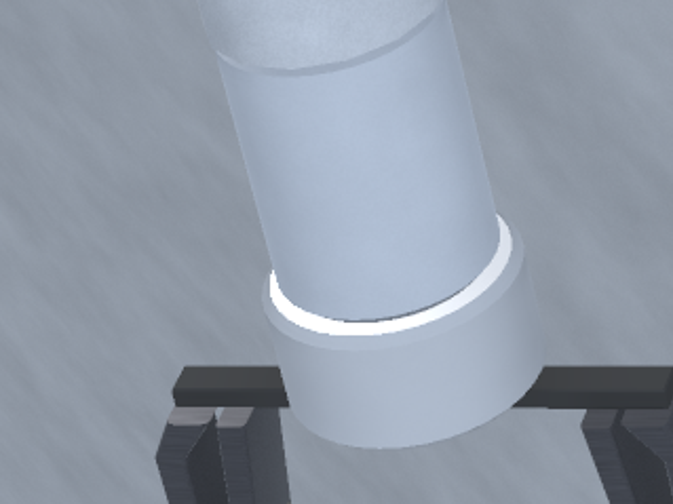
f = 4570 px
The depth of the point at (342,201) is 107.9 centimetres.
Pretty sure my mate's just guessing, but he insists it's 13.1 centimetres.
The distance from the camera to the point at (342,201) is 107.9 centimetres.
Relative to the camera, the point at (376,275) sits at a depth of 109 centimetres.
